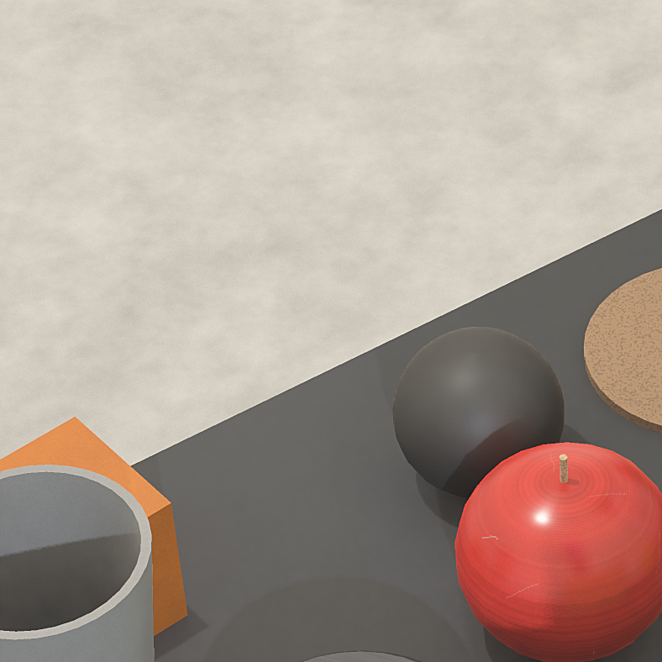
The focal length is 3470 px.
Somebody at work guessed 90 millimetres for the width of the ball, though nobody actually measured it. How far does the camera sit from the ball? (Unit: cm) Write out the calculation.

True span ~ 5.5 cm
Opposite edges: (402, 449), (545, 360)
Span in pixels = sqrt((545 - 402)**2 + (449 - 360)**2) = 168 px
Distance from the camera = focal length * true span / span in pixels = 3470 * 5.5 / 168 = 113.6 cm
